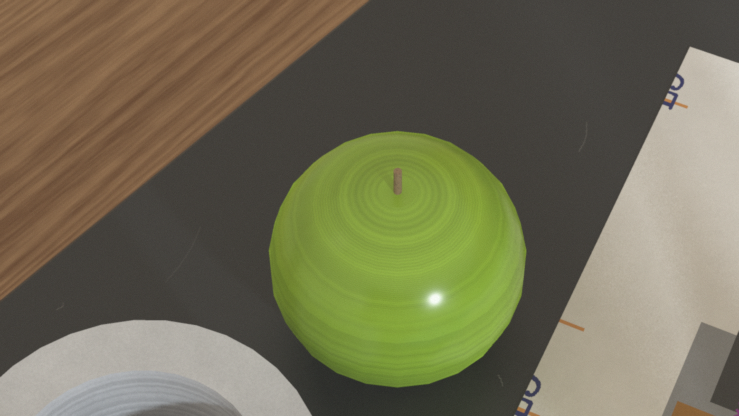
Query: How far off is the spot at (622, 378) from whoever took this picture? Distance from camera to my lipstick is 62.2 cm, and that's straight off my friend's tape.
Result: 53.6 cm
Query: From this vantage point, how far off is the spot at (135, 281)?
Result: 56.1 cm
